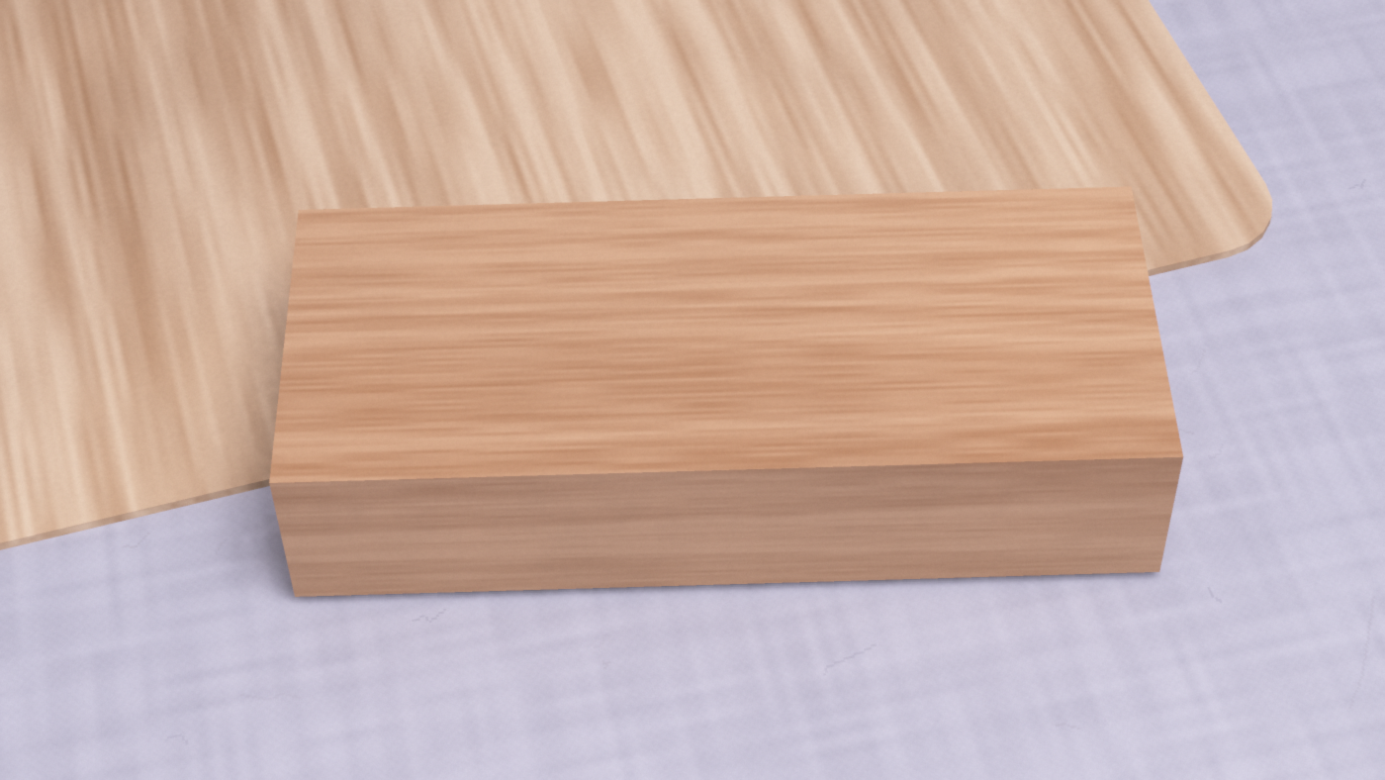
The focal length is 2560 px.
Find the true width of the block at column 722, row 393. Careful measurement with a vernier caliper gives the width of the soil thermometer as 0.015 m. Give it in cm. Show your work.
Depth ≈ 34.8 cm
Edge pixels: (718, 198), (729, 583)
Apparent span = √((729 − 718)² + (583 − 198)²) = 385 px
Physical span = depth × apparent span ÷ focal length = 34.8 × 385 ÷ 2560 = 5.2 cm
